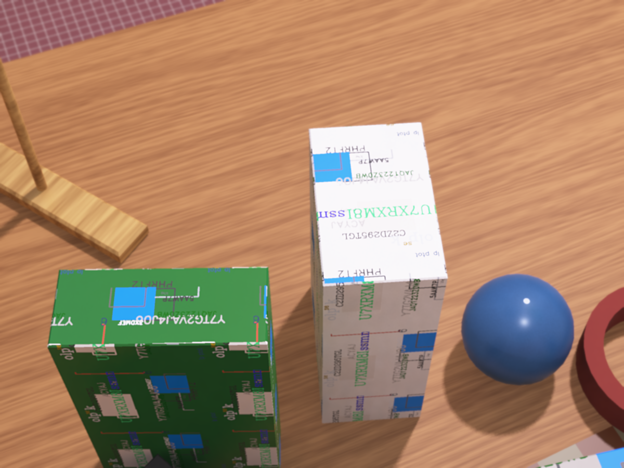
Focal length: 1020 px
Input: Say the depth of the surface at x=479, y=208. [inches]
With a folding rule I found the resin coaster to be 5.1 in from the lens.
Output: Roughly 27.7 in from the viewpoint.
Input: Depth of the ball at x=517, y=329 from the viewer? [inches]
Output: Estimated at 22.8 in.
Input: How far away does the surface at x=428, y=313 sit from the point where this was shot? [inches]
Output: The depth is 20.2 in.
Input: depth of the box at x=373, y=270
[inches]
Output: The box at x=373, y=270 sits about 19.2 in away.
